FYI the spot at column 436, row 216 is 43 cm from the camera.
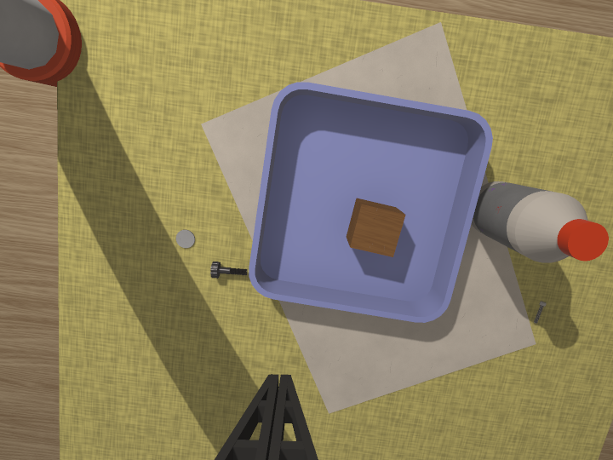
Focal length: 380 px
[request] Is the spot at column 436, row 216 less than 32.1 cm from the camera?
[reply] no
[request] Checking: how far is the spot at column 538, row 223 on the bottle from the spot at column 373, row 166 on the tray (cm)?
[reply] 17 cm
